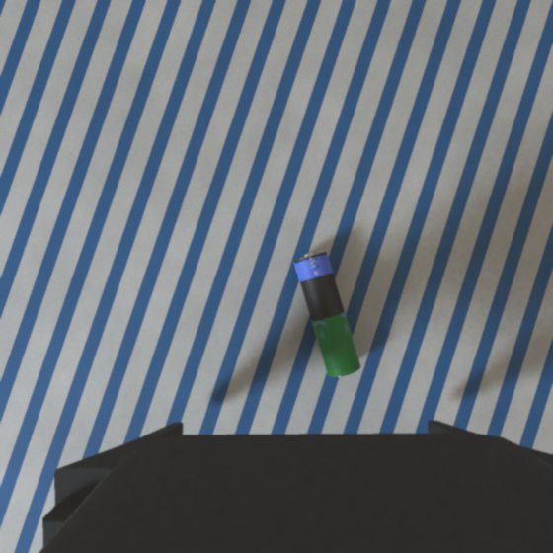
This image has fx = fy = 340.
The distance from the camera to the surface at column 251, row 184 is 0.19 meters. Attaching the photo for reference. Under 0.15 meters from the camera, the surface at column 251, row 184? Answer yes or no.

No.

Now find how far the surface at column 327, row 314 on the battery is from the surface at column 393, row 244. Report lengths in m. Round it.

It comes to 0.06 meters.

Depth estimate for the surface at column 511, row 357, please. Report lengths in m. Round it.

That's 0.19 meters.

